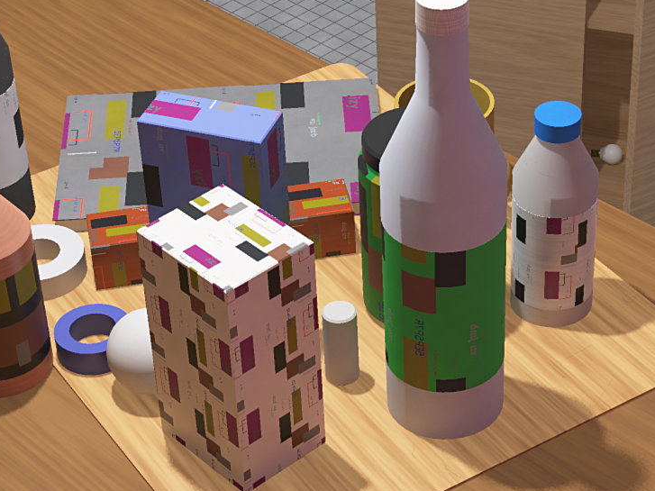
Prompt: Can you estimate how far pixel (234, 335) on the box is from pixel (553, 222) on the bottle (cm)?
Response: The direct distance between pixel (553, 222) on the bottle and pixel (234, 335) on the box works out to 25.3 centimetres.

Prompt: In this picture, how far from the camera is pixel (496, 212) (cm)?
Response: Pixel (496, 212) has a depth from the camera of 111.4 centimetres.

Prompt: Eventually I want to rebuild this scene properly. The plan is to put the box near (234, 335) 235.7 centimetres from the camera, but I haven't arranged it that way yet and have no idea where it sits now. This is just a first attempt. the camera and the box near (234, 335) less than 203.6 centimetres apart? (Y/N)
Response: Y

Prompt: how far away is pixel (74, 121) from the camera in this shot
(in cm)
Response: Pixel (74, 121) has a depth from the camera of 149.4 centimetres.

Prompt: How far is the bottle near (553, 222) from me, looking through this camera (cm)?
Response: The distance between the lens and the bottle near (553, 222) is 123.4 centimetres.

